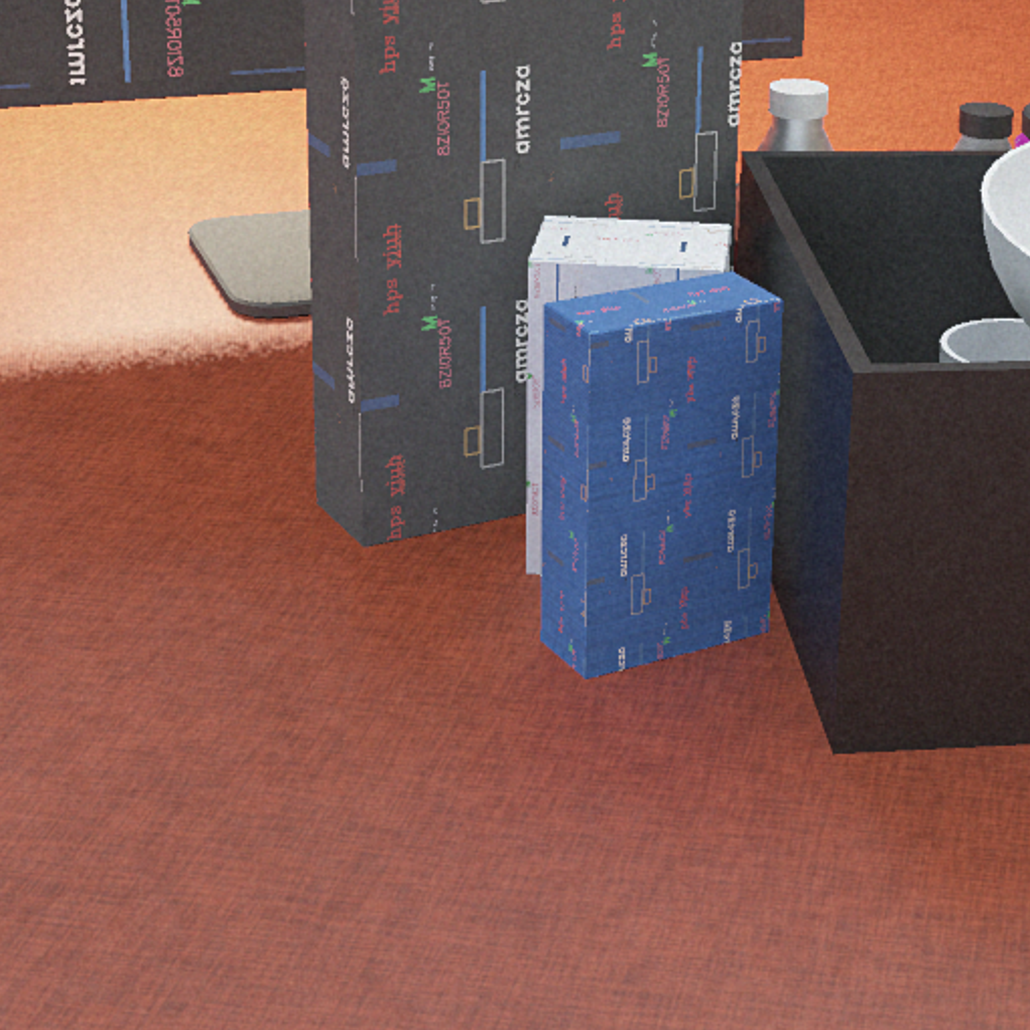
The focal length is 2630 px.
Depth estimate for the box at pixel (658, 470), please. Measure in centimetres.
112.4
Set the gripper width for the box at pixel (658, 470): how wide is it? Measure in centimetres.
10.3
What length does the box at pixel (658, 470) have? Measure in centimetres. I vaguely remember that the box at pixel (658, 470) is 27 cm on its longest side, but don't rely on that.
16.7
